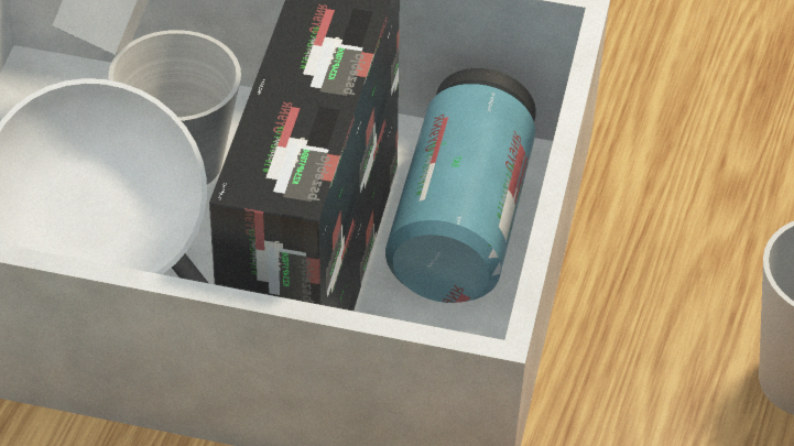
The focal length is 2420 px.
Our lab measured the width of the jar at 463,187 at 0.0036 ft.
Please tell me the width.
I think there's been a mix-up: it looks like 0.2 ft, not 0.0036 ft.

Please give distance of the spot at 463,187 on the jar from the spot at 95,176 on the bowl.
I get 0.7 ft.

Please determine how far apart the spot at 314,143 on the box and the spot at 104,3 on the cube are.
0.7 ft

